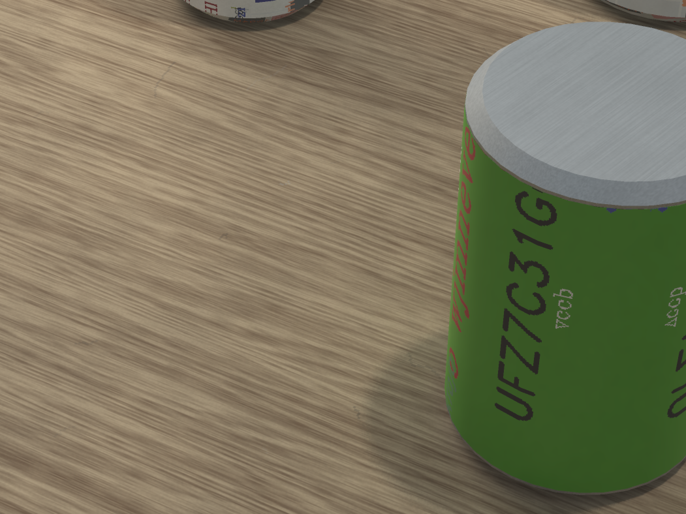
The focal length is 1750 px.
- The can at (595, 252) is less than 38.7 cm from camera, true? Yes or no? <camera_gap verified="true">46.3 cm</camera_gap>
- no
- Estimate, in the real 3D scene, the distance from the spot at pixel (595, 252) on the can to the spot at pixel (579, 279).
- approx. 1.1 cm
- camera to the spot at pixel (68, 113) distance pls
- approx. 67.4 cm
